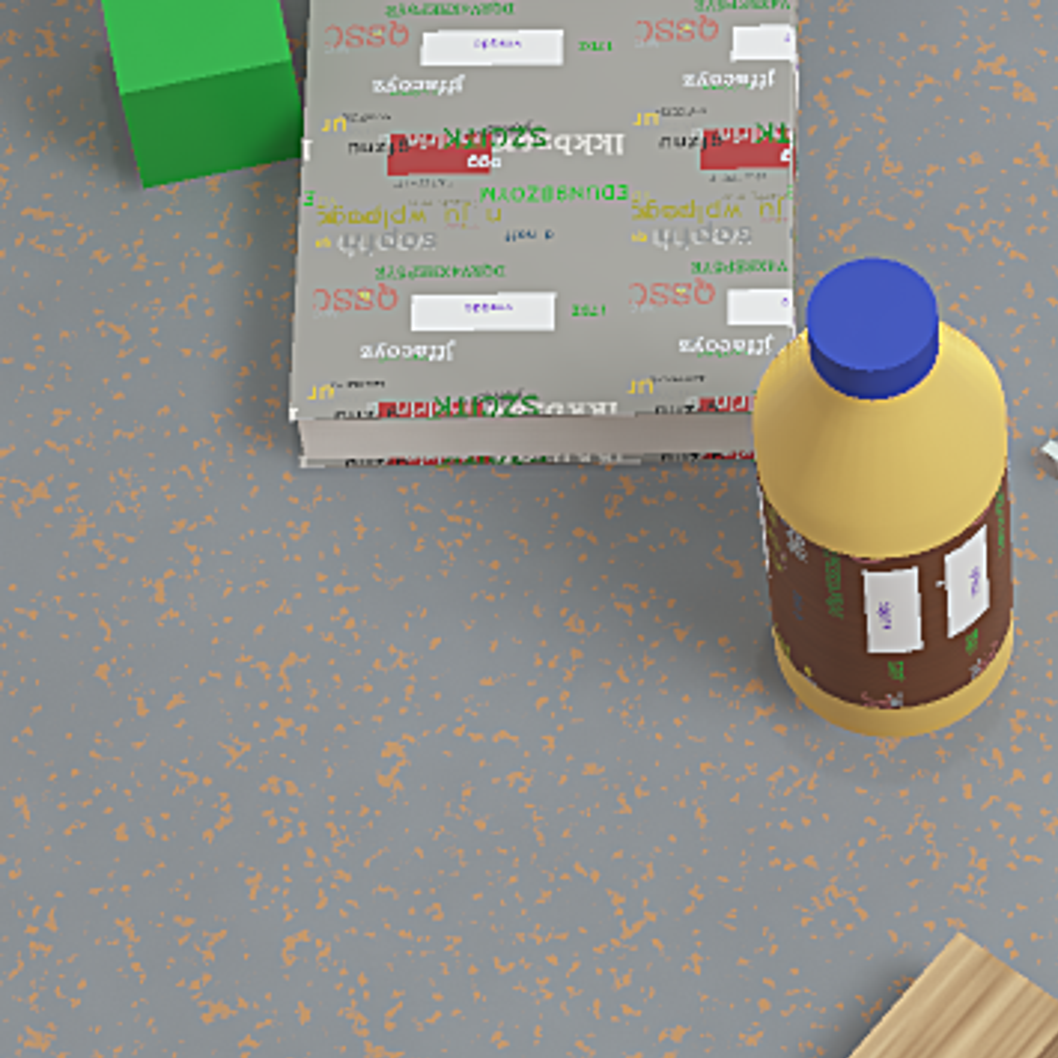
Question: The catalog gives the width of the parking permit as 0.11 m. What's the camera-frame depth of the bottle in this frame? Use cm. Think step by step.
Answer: Physical span ≈ 5.8 cm
Edge pixels: (762, 507), (1009, 488)
Apparent span = √((1009 − 762)² + (507 − 488)²) = 248 px
Focal length ≈ 6550 px
Depth = focal length × physical span / apparent span = 6550 × 5.8 / 248 = 153.2 cm
